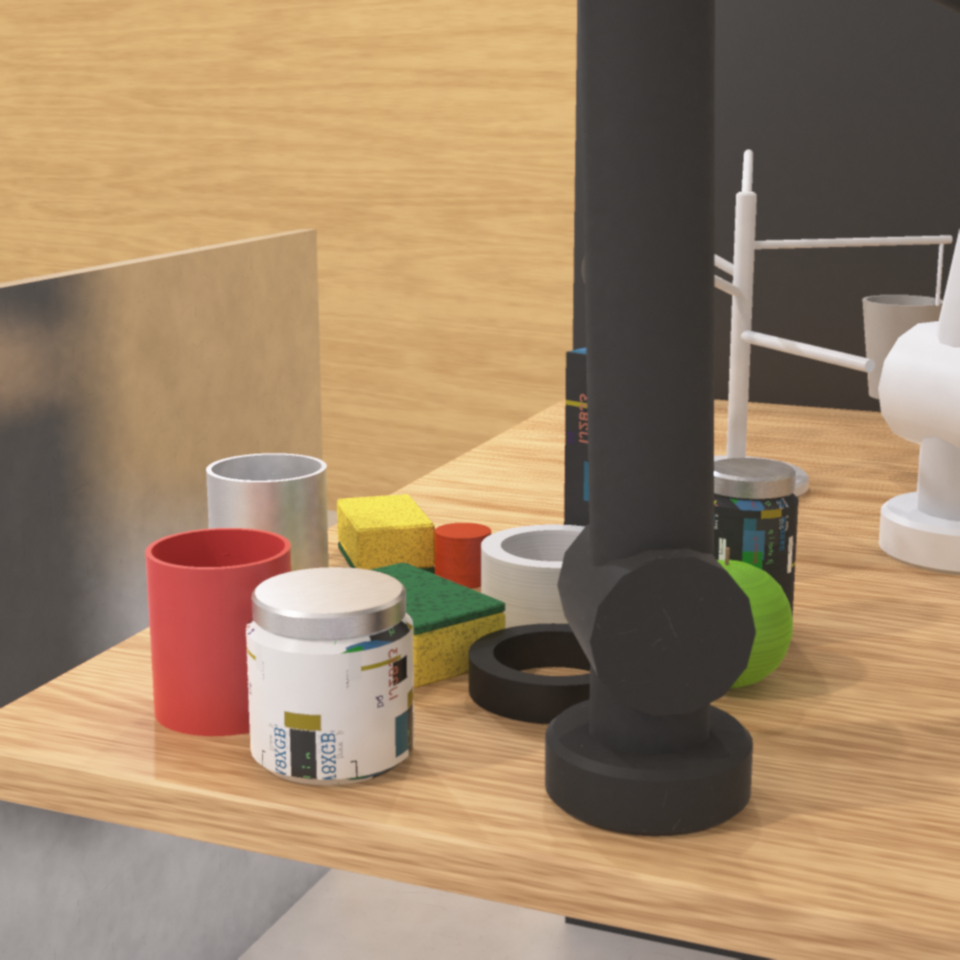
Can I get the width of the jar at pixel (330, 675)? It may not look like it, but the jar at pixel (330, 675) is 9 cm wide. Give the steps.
True size ~ 9.0 cm (your figure)
So the width is 9.0 cm.
